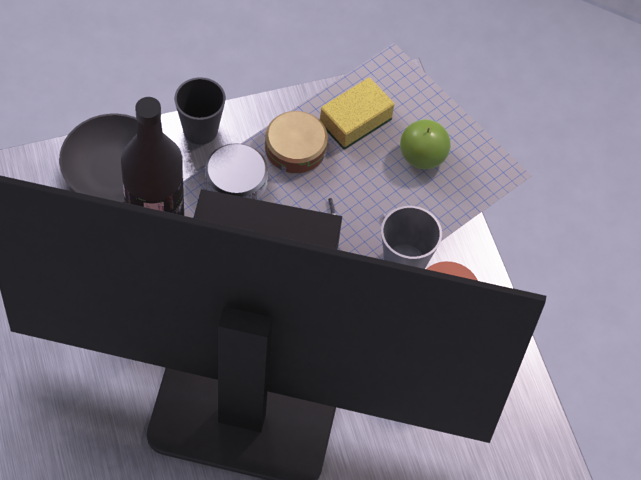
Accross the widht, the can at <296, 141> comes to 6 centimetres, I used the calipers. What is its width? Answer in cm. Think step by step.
Physical span ~ 6.0 cm (from the question)
So the width is 6.0 cm.
